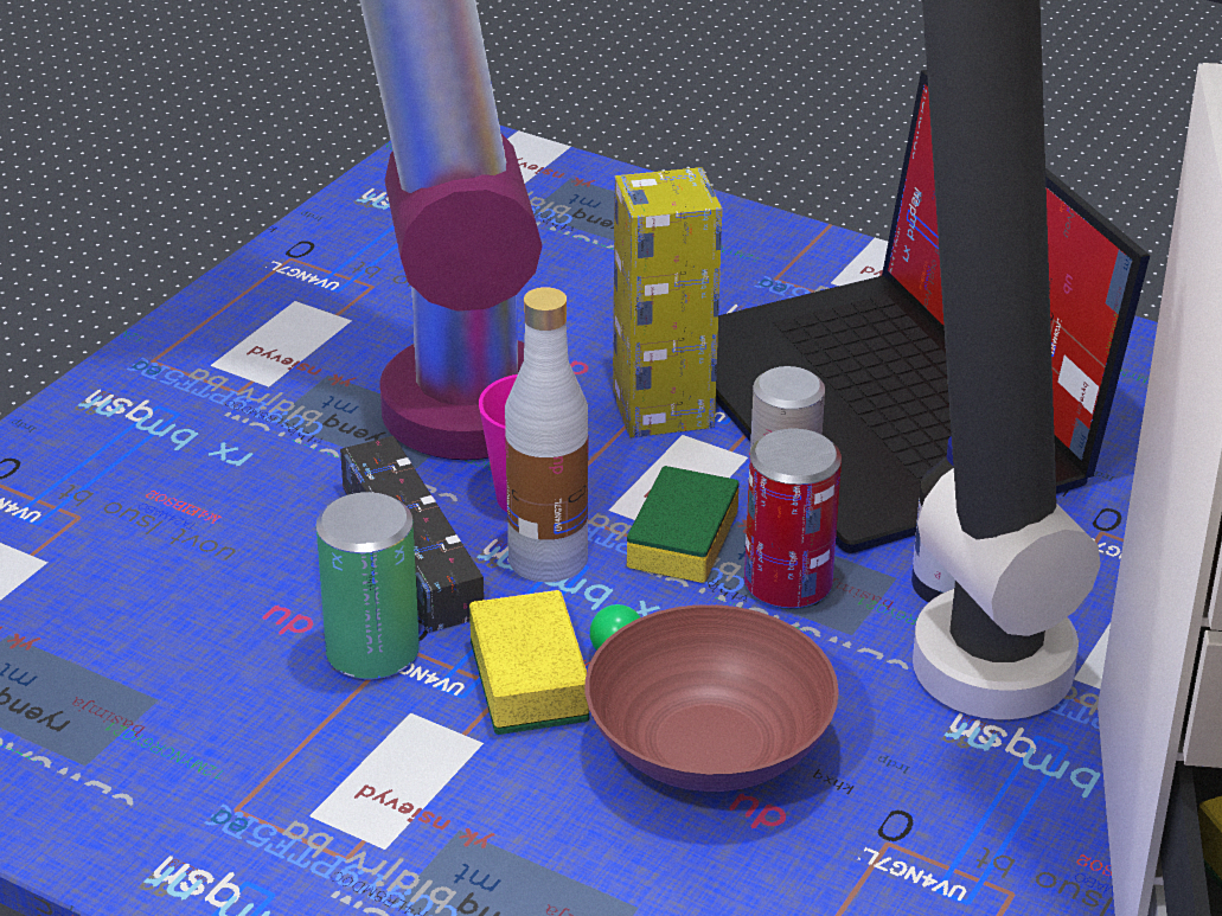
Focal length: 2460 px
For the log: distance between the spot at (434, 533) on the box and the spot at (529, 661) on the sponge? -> 0.16m.
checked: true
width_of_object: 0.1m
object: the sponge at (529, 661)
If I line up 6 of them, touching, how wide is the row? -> 0.6m.
